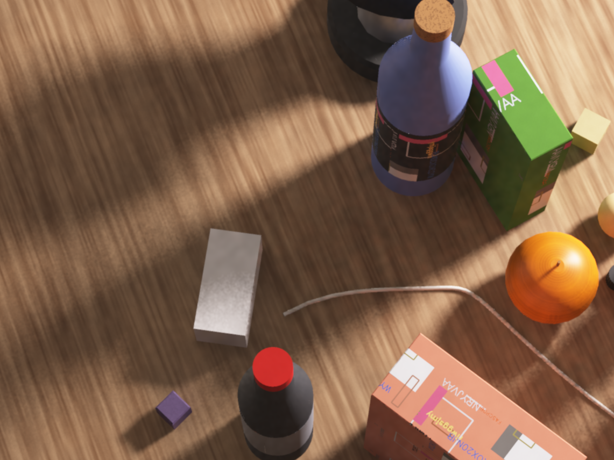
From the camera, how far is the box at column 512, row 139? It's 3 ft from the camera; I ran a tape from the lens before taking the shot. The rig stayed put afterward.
3 ft
